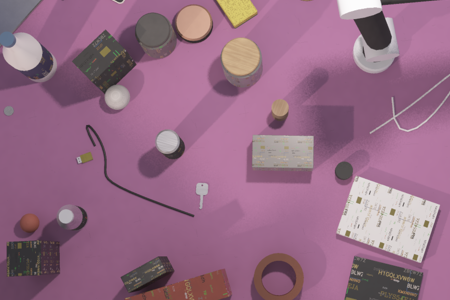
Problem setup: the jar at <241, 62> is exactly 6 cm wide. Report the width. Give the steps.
True span ≈ 6.0 cm (from the question)
Answer: 6.0 cm
